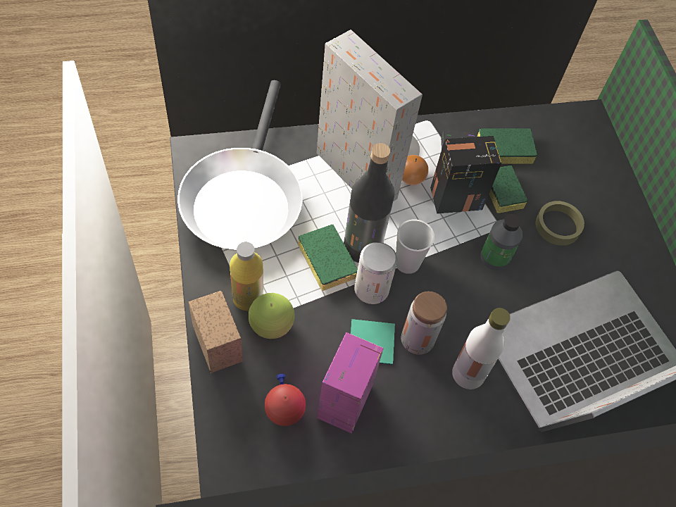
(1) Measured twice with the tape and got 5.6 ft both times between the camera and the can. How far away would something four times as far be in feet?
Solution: That would be 22.4 ft.
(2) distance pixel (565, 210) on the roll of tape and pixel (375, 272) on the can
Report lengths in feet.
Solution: Between pixel (565, 210) on the roll of tape and pixel (375, 272) on the can, the distance is 2 ft.
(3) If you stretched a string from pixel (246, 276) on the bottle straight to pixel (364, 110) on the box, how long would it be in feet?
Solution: Between pixel (246, 276) on the bottle and pixel (364, 110) on the box, the distance is 1.5 ft.
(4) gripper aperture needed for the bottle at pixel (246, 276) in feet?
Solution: Measured across, the bottle at pixel (246, 276) comes to 0.2 ft.
